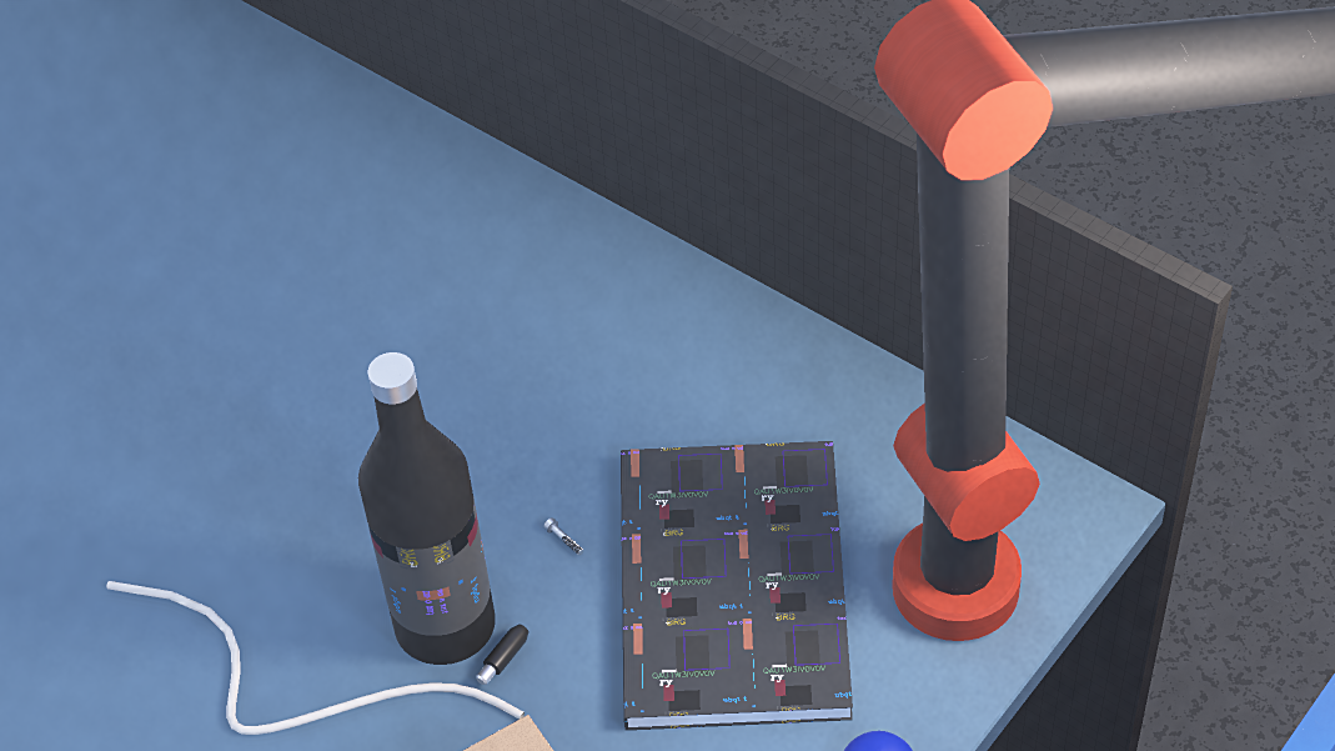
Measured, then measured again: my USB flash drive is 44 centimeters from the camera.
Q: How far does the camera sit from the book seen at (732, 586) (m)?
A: That's 1.89 meters.
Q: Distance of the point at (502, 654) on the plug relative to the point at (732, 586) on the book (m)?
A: ~0.18 meters
